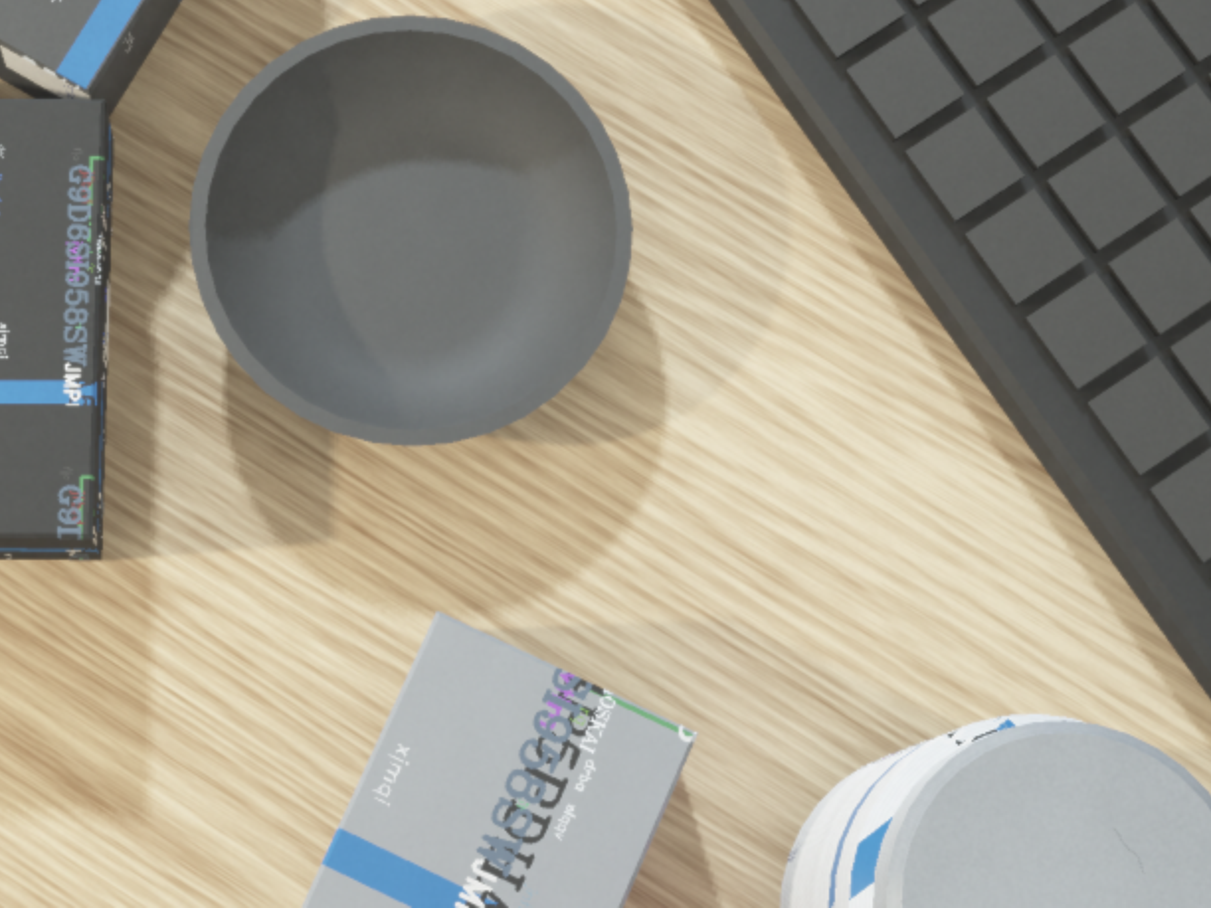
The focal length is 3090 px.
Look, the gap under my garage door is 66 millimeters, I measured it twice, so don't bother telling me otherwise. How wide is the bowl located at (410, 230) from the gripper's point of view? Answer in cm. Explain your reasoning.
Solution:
Depth ~ 57.4 cm
Edge pixels: (256, 76), (565, 385)
Size in pixels = sqrt((565 - 256)**2 + (385 - 76)**2) = 437 px
Actual size = depth * size in pixels / focal length = 57.4 * 437 / 3090 = 8.1 cm
